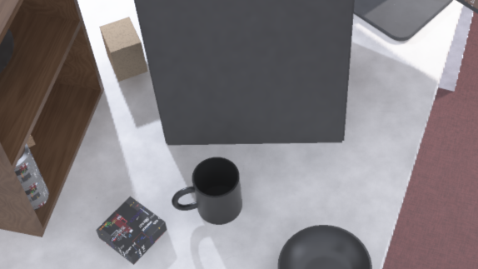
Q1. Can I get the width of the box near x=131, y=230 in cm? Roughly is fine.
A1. ~8 centimetres.

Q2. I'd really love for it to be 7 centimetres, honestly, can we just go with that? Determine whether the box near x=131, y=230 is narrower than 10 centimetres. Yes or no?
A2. Yes.

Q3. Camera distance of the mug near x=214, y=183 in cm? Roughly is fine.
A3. ~136 centimetres.

